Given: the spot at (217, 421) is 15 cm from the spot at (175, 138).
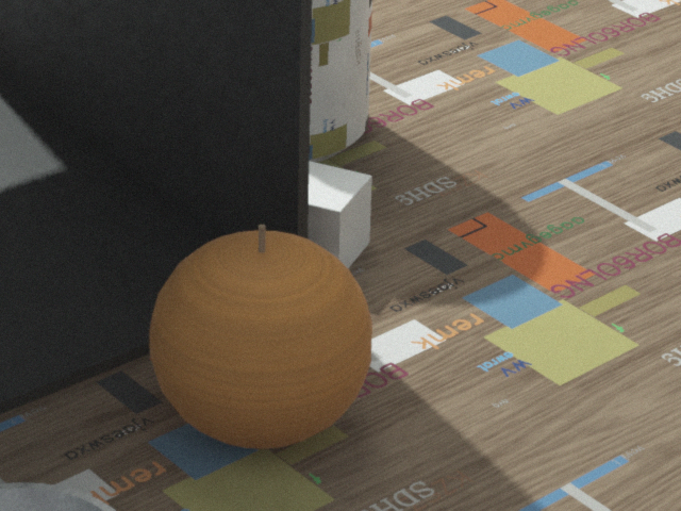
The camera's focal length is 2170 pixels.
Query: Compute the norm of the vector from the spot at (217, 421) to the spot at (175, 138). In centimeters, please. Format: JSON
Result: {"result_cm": 15}
